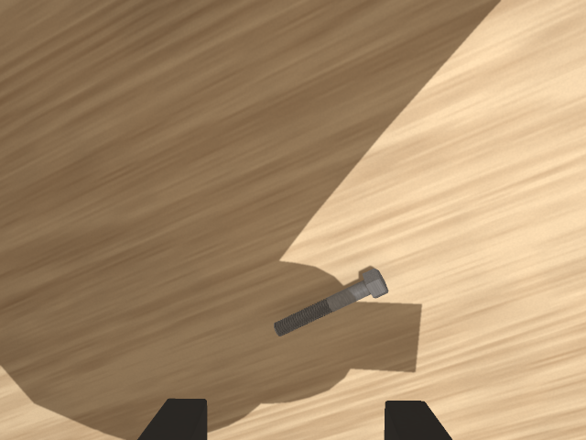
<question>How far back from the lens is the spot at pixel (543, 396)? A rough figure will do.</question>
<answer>17 cm</answer>
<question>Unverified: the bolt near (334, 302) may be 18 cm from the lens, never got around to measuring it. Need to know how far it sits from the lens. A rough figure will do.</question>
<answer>17 cm</answer>
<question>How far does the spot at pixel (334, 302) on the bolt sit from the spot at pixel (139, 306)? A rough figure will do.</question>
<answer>8 cm</answer>
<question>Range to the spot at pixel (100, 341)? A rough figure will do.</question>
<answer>19 cm</answer>
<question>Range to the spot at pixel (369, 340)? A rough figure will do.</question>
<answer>18 cm</answer>
